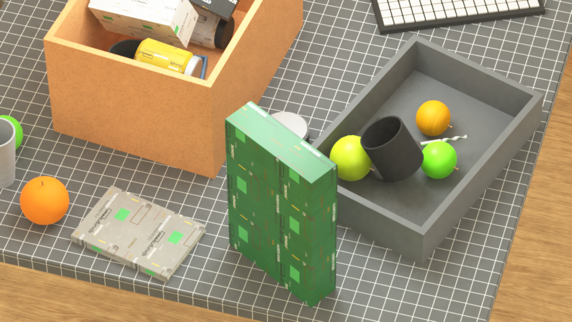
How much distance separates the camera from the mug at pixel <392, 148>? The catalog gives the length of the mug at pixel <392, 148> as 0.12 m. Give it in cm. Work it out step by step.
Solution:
Actual size: about 12.0 cm (given)
Opposite edges: (374, 121), (410, 176)
Size in pixels = sqrt((410 - 374)^2 + (176 - 121)^2) = 66 px
Focal length: about 2350 px
Distance = focal length * actual size / size in pixels = 2350 * 12.0 / 66 = 427.3 cm
